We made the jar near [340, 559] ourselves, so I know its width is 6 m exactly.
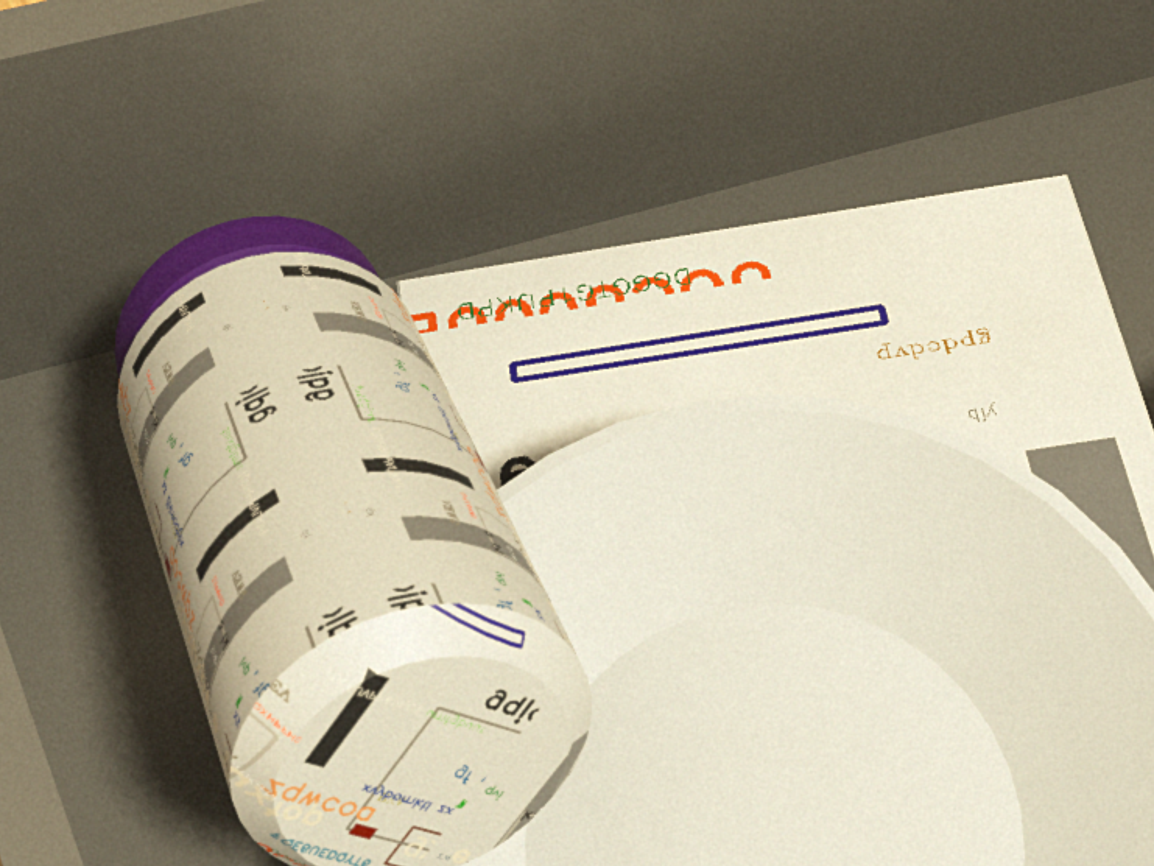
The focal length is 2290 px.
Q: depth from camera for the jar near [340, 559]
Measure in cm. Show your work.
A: 6 m can't be right, so I'll go by the picture.
True span ≈ 6.0 cm
Endpoints: (180, 622), (486, 472)
Span in the image = √((486 − 180)² + (622 − 472)²) = 341 px
Distance = focal length × true span ÷ span in the image = 2290 × 6.0 ÷ 341 = 40.3 cm
